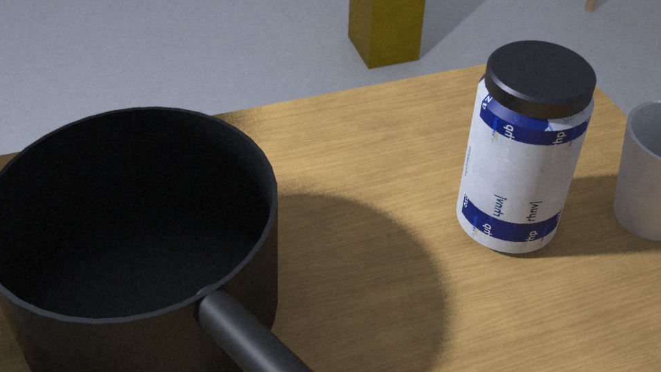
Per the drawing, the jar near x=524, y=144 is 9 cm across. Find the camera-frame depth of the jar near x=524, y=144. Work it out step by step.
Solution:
Real span = 9.0 cm (from the question)
Opposite edges: (470, 130), (576, 162)
Apparent span = √((576 − 470)² + (162 − 130)²) = 111 px
Focal length ≈ 760 px
Distance = focal length × real span ÷ apparent span = 760 × 9.0 ÷ 111 = 61.6 cm
